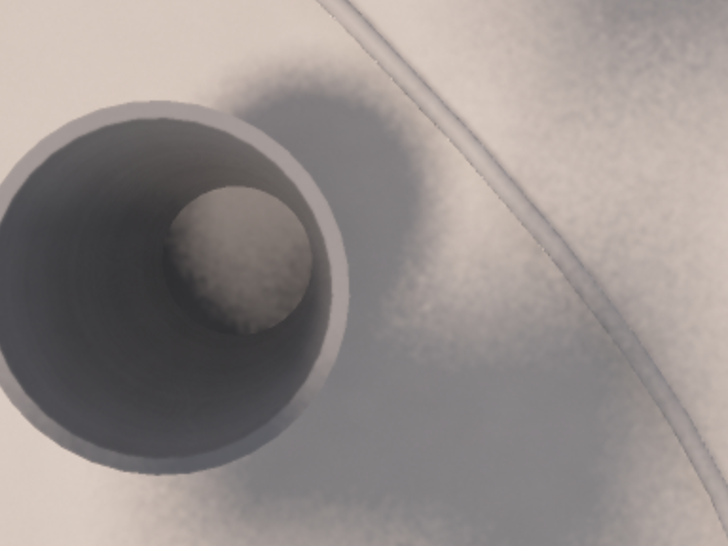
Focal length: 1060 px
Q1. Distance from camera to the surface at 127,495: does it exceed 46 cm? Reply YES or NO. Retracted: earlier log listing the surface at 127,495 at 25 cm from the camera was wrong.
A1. NO

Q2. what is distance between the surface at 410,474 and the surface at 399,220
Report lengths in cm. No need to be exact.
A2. approx 7 cm

